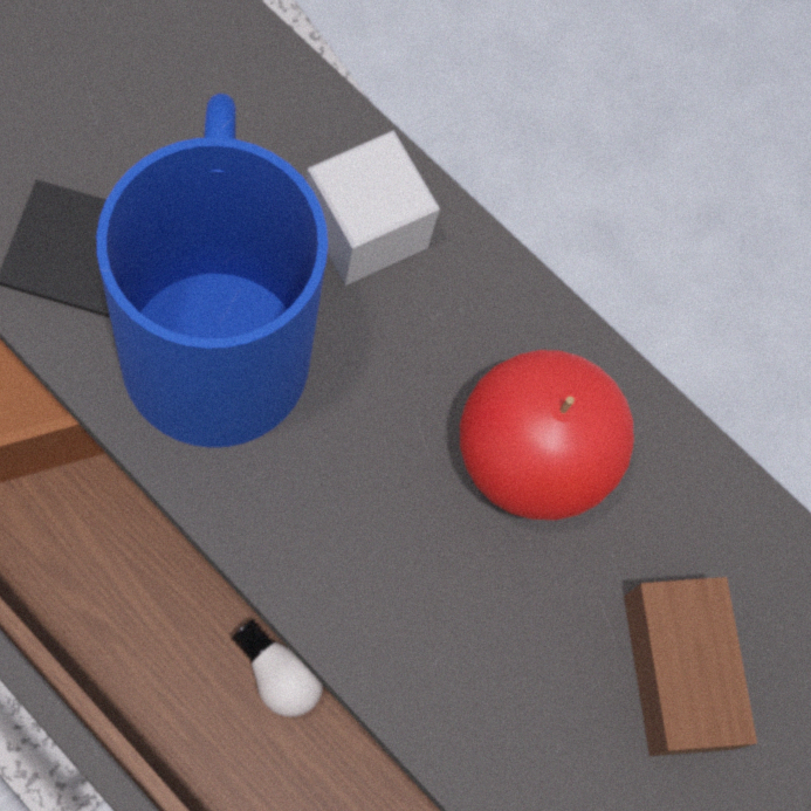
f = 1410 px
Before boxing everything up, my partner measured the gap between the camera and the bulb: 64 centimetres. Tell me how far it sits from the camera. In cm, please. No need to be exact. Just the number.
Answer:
64
